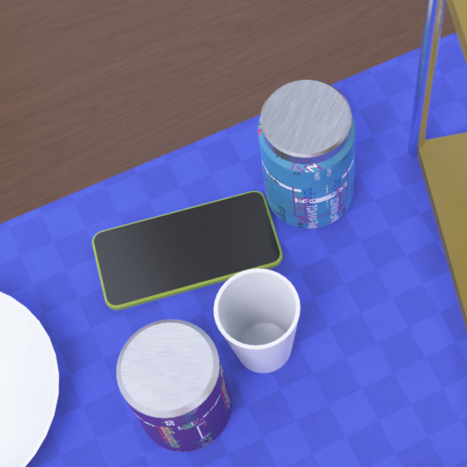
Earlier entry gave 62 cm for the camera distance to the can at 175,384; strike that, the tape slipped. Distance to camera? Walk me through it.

True size ≈ 7.0 cm
Endpoints: (133, 412), (219, 358)
Size in pixels = √((219 − 133)² + (412 − 358)²) = 102 px
Focal length ≈ 1070 px
Depth = focal length × true size / size in pixels = 1070 × 7.0 / 102 = 73.4 cm
